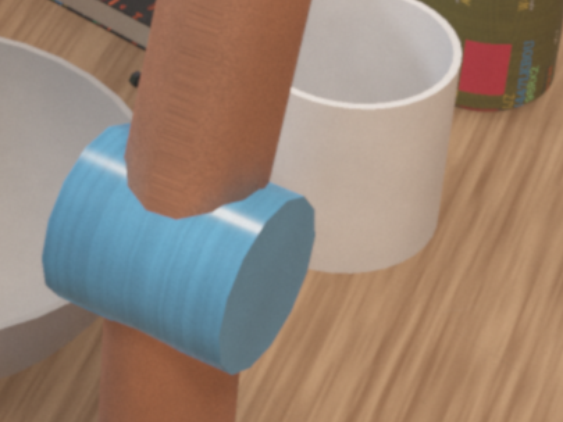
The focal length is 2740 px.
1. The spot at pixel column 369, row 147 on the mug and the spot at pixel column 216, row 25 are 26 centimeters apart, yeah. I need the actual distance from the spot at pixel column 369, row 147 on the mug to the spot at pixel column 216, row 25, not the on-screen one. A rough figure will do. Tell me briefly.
26 centimeters
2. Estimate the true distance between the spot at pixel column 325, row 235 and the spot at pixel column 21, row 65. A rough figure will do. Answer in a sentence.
I get 14 centimeters.
